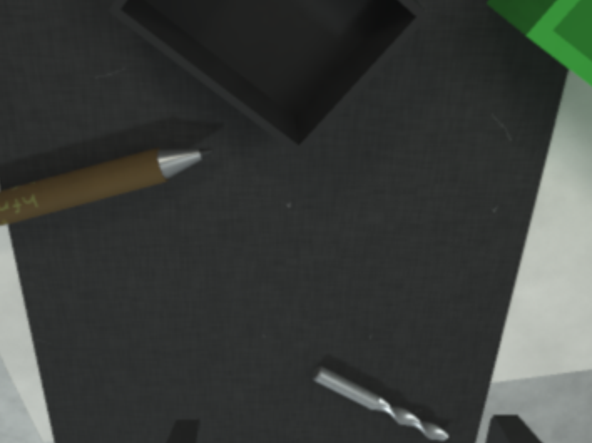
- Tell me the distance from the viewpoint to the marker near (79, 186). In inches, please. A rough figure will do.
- The depth is 14 inches.
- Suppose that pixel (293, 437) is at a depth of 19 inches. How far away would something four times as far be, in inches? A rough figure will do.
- That comes to 76 inches.
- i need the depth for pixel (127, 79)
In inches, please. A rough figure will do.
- That's 14 inches.
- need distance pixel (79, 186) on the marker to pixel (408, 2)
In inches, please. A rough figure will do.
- It comes to 7 inches.
